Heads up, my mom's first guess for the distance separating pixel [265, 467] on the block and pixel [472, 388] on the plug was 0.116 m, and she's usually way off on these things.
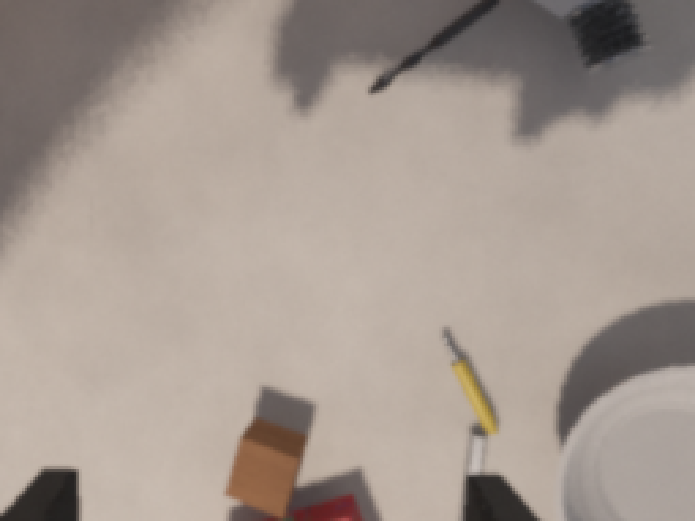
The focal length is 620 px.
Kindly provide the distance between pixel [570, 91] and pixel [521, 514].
In the real scene, pixel [570, 91] and pixel [521, 514] are separated by 0.215 m, point to point.
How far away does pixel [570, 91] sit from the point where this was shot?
The z-distance from the camera to pixel [570, 91] is 0.293 m.
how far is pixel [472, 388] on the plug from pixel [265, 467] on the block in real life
A straight line from pixel [265, 467] on the block to pixel [472, 388] on the plug would be 0.102 m long.
